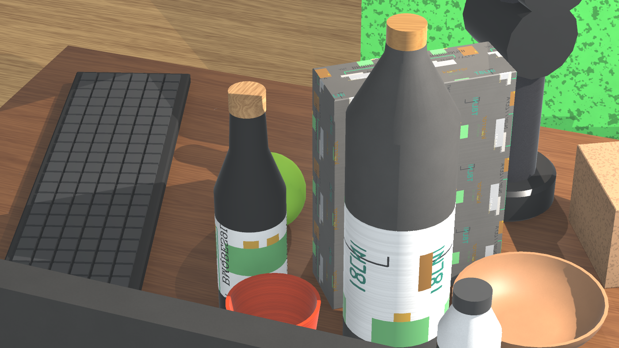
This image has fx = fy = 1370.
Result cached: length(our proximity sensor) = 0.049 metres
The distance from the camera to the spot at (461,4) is 2.379 metres.
